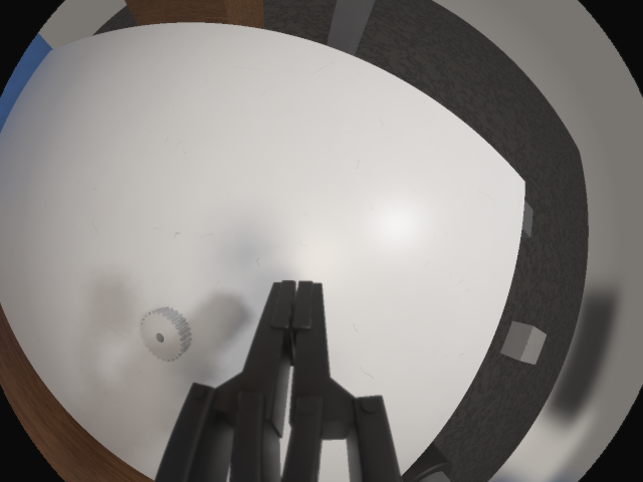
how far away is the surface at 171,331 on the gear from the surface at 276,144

roughly 7 inches

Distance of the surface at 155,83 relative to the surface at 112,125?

roughly 3 inches

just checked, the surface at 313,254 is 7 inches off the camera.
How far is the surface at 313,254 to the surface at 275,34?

roughly 11 inches

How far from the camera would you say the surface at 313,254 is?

7 inches

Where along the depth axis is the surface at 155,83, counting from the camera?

roughly 6 inches

